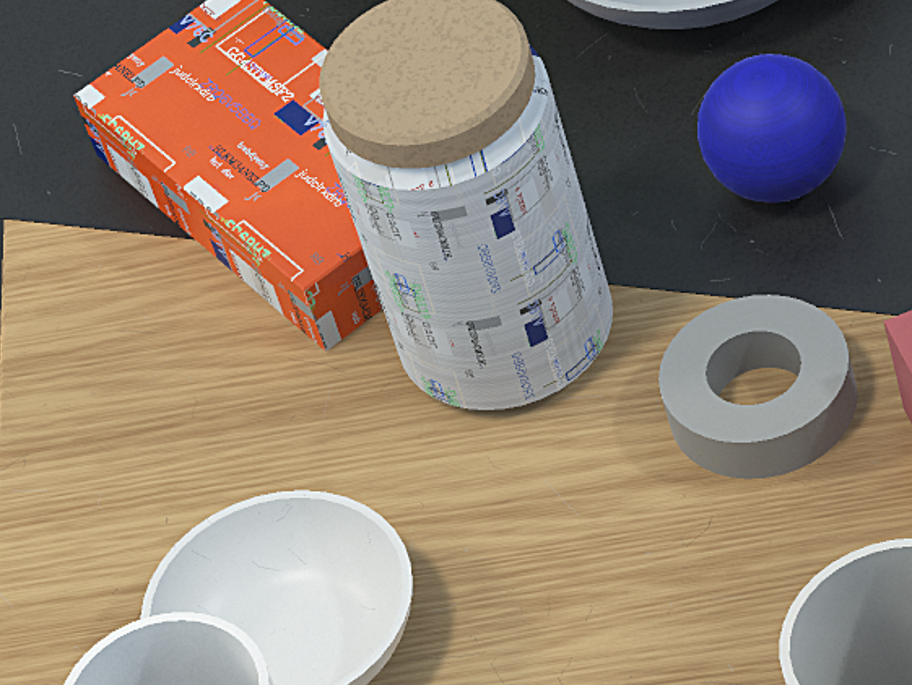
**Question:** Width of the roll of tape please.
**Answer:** Roughly 0.2 feet.

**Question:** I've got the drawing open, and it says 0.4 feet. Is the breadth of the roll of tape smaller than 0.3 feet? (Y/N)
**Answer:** N.

